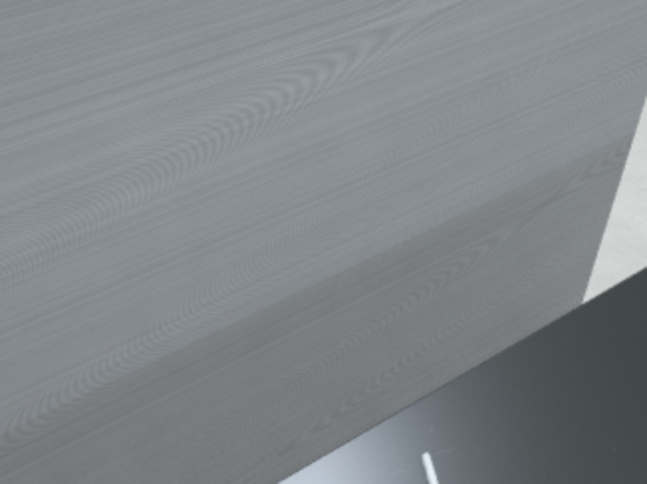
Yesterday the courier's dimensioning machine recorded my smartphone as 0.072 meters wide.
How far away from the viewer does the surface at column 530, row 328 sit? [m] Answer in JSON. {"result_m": 1.219}
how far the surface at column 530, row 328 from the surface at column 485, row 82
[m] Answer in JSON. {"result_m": 0.522}
